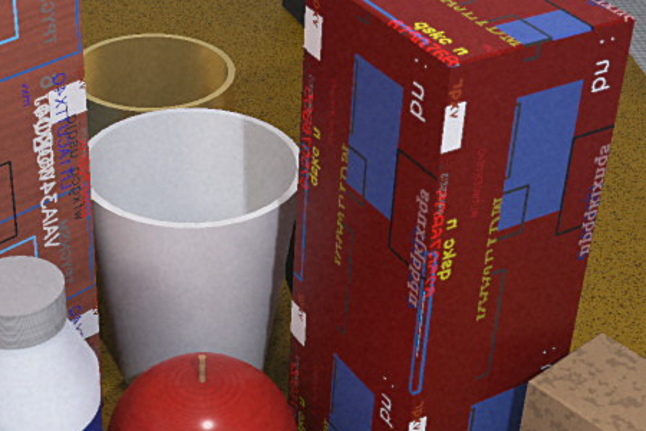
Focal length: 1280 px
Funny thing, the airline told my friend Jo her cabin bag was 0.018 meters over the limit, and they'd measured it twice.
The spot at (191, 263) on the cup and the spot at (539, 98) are 0.154 meters apart.
